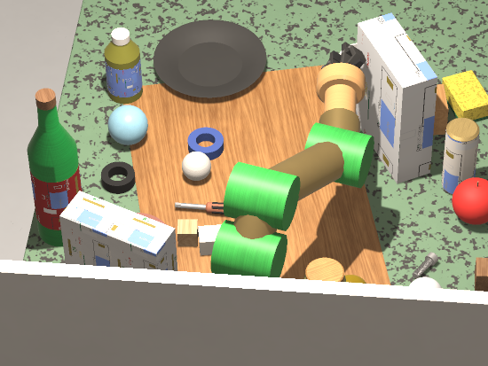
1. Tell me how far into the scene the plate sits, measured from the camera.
Approximately 3.4 m
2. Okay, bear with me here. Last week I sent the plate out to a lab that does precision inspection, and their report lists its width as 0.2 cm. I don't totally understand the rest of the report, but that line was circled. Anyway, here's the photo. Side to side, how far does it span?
That 0.2 cm doesn't fit this picture. I'd estimate 0.2 m.
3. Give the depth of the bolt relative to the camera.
Approximately 3.1 m
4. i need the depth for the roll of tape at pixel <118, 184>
Approximately 3.2 m
